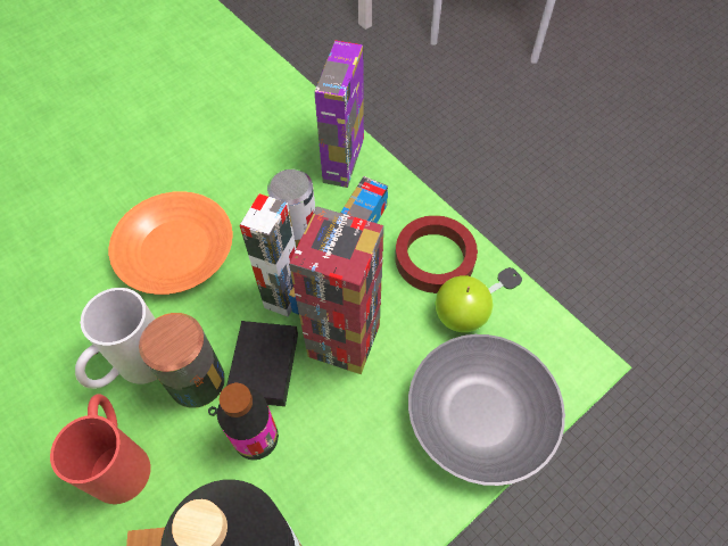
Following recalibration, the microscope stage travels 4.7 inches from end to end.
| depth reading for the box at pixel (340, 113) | 30 inches |
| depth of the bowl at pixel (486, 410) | 29 inches |
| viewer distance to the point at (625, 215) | 78 inches |
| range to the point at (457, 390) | 29 inches |
